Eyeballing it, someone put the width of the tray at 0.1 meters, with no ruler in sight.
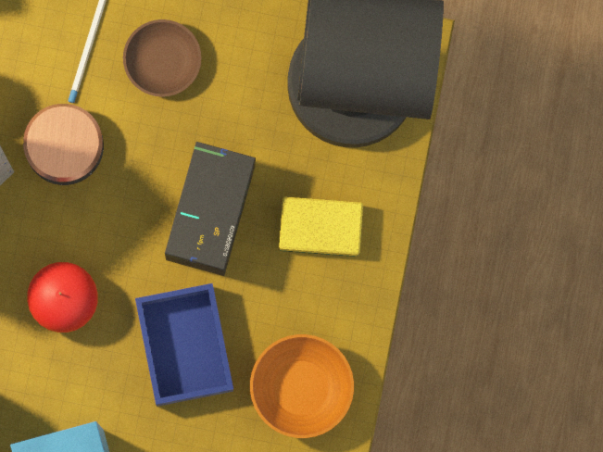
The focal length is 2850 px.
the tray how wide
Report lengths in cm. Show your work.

Depth ≈ 305.6 cm
Edges: (145, 352), (222, 337)
Size in the image = √((222 − 145)² + (352 − 337)²) = 78 px
Actual size = depth × size in the image / focal length = 305.6 × 78 / 2850 = 8.4 cm
